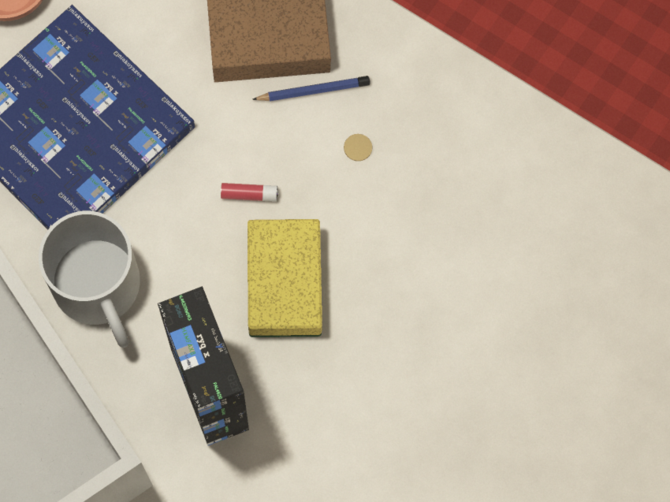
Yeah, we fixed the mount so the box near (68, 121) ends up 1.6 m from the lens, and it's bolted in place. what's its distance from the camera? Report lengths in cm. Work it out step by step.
Distance from the camera ≈ 160.0 cm (given)
There's nothing to calculate: the depth is 160.0 cm.
